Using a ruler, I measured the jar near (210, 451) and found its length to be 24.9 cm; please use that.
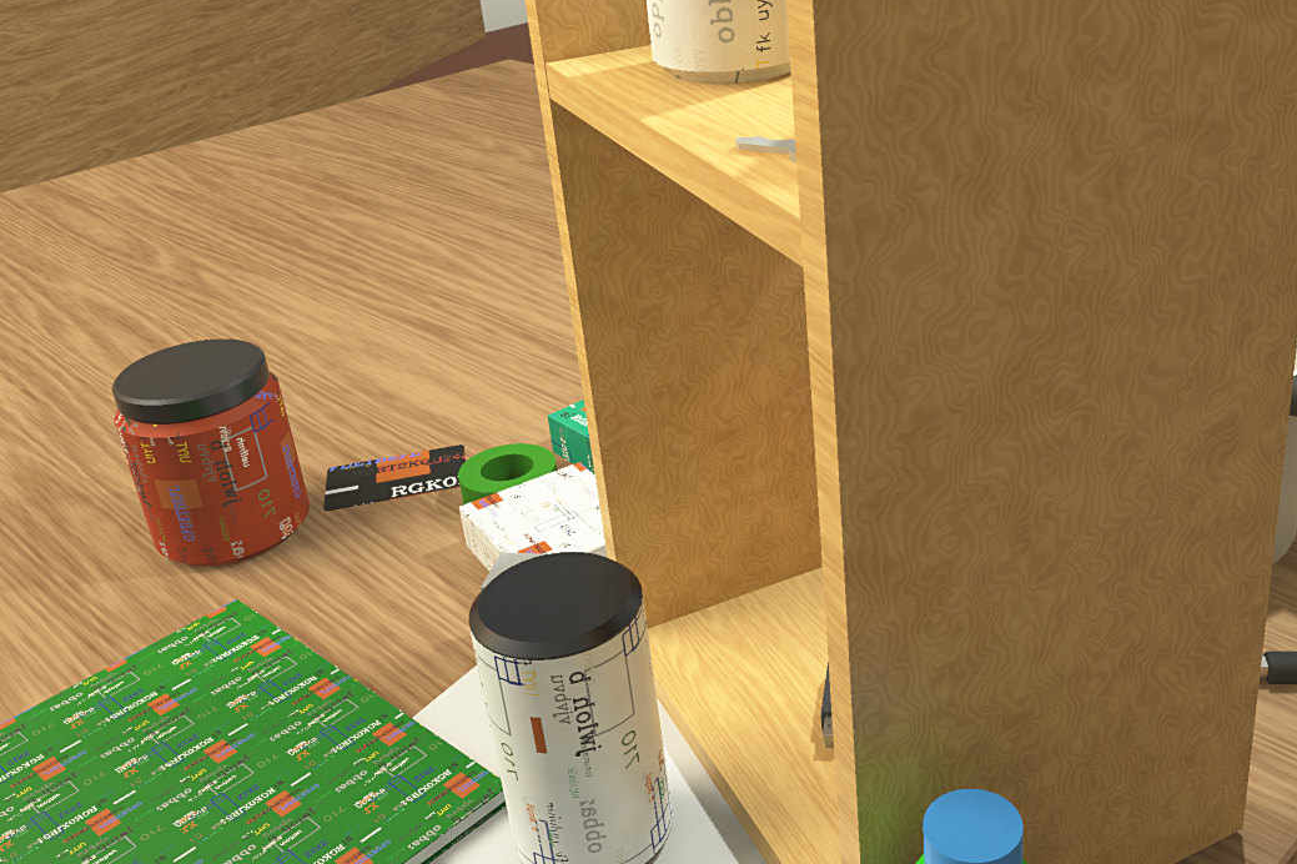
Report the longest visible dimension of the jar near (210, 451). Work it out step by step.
Real size ≈ 24.9 cm, as given
So the length is 24.9 cm.
